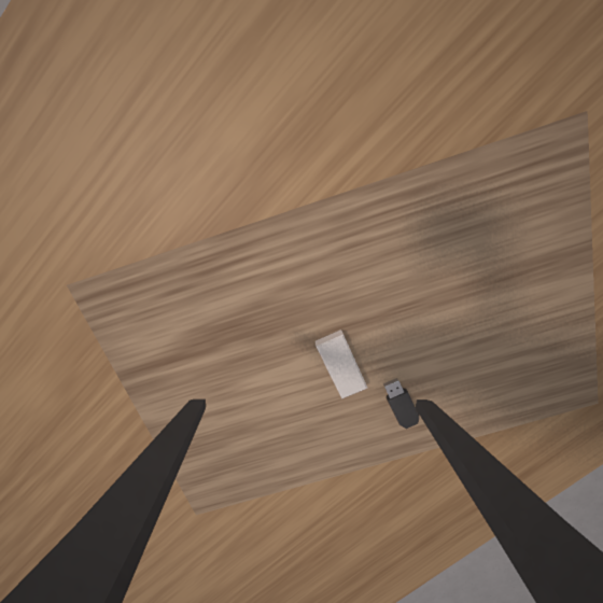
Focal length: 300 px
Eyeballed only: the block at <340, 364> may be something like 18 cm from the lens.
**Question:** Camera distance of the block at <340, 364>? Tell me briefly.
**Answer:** 22.3 cm or so.

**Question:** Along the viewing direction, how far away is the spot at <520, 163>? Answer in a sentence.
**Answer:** It's 19.8 cm away.

